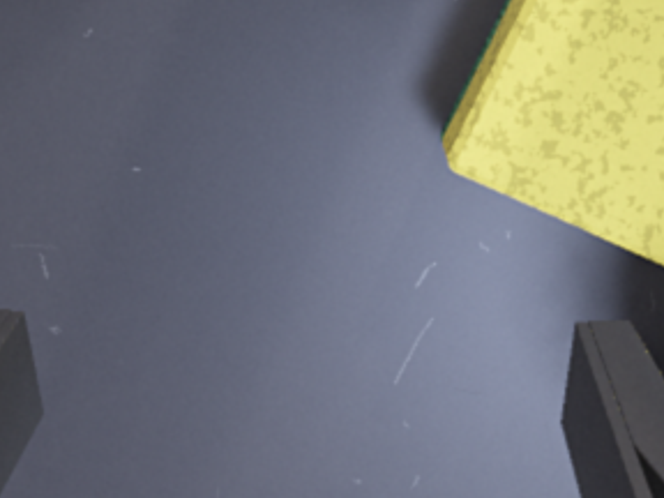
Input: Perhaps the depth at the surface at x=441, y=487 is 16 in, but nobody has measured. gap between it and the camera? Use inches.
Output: 9.9
